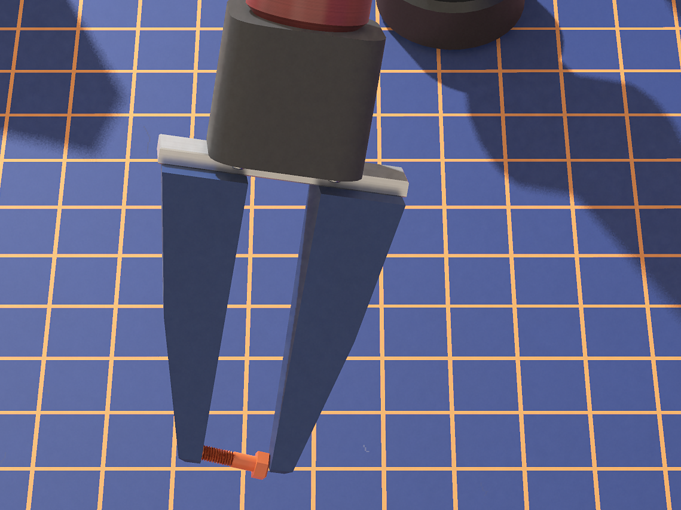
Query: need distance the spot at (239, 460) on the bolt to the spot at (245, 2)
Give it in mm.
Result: The spot at (239, 460) on the bolt and the spot at (245, 2) are 169 millimetres apart.
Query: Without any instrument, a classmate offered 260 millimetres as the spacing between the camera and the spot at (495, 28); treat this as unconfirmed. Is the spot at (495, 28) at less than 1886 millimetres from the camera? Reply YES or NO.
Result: YES.
